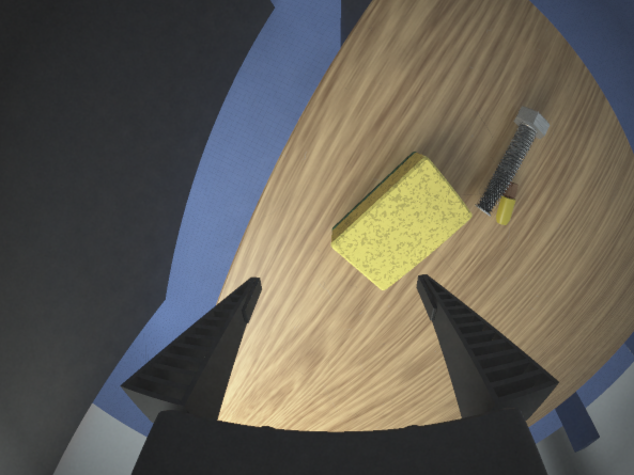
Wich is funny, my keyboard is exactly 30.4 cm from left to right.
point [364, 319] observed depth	29.5 cm
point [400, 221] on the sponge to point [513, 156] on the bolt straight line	12.4 cm
